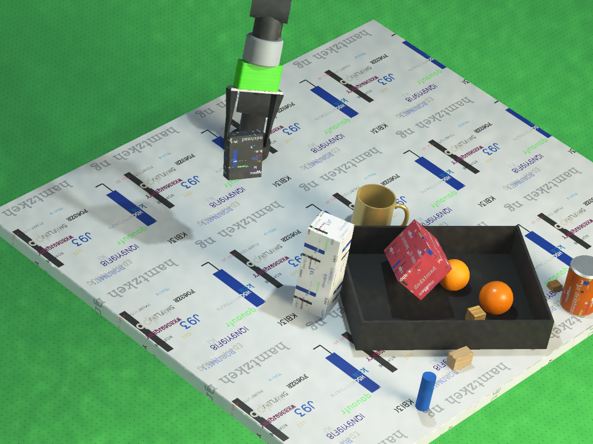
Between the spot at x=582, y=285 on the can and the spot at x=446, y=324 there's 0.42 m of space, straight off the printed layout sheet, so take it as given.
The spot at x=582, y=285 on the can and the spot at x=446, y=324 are 0.42 m apart.
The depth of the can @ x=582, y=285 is 6.94 m.
